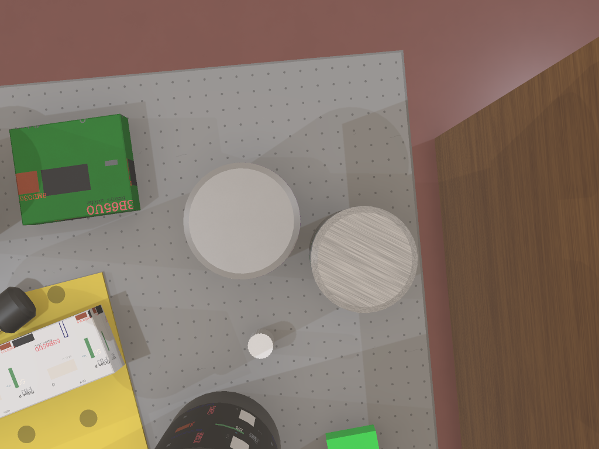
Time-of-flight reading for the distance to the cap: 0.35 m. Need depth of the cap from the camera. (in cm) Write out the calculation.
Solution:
Distance from the camera ≈ 35.0 cm (as stated)
There's nothing to calculate: the depth is 35.0 cm.
